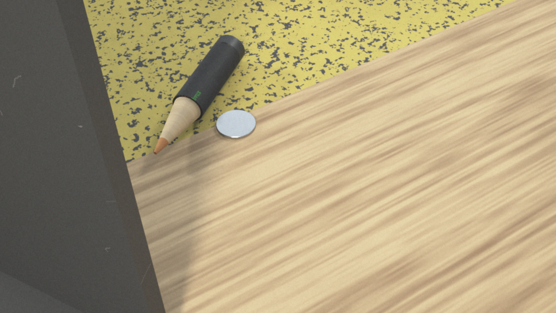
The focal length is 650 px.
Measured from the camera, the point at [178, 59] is 39.4 cm away.
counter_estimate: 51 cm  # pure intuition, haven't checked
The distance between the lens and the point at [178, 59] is 39.4 cm.
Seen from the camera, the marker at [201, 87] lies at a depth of 34.9 cm.
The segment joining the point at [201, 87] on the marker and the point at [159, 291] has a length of 14.3 cm.
